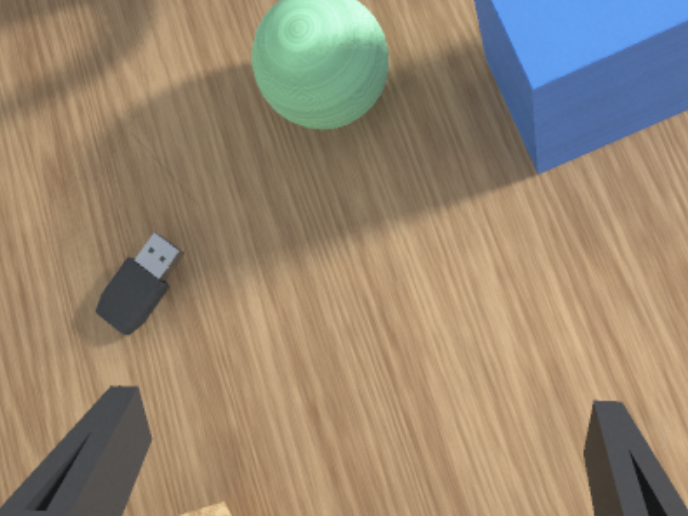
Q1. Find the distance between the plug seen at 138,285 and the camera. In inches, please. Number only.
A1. 10.2

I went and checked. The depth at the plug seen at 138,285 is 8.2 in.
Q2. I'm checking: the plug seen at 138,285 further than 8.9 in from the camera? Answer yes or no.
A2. No.

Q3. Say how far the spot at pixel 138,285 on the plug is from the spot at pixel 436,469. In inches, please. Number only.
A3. 3.7

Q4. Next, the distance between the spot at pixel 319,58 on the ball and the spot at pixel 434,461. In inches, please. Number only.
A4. 4

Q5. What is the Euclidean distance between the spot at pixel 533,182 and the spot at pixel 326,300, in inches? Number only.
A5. 2.5

